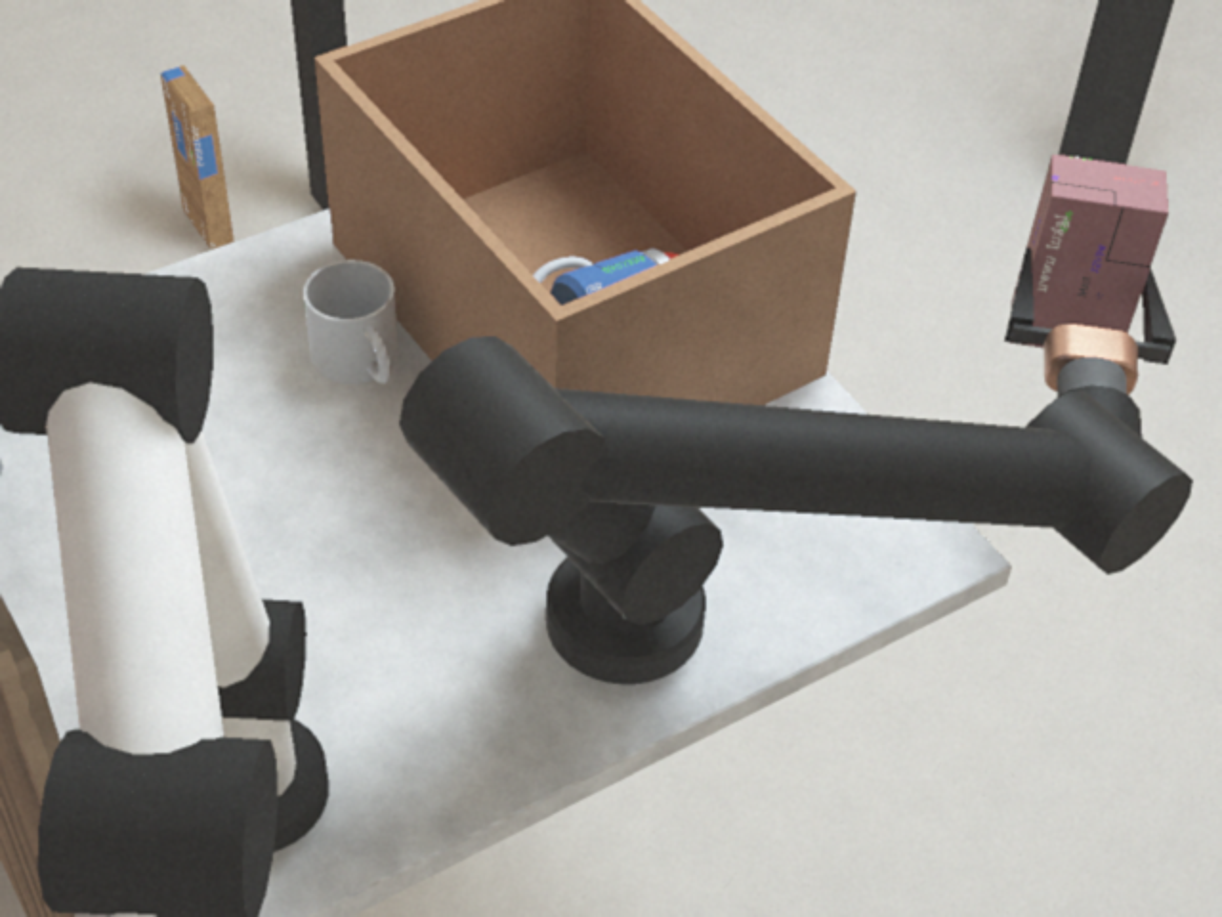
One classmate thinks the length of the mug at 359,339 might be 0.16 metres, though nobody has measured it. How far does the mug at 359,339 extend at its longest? Probably 0.11 metres.
